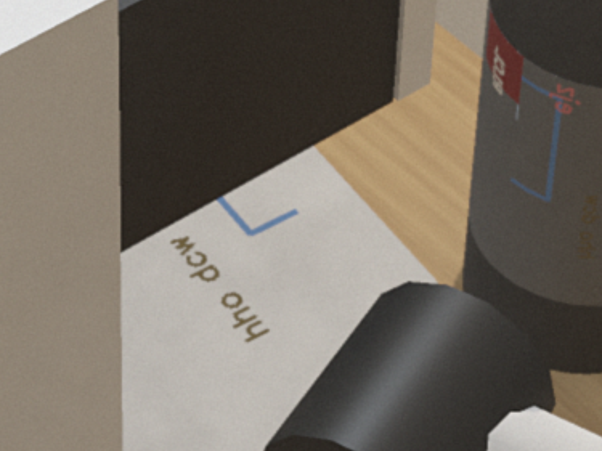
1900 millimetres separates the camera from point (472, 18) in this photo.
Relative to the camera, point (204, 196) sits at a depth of 795 millimetres.
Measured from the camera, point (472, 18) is 1900 millimetres away.
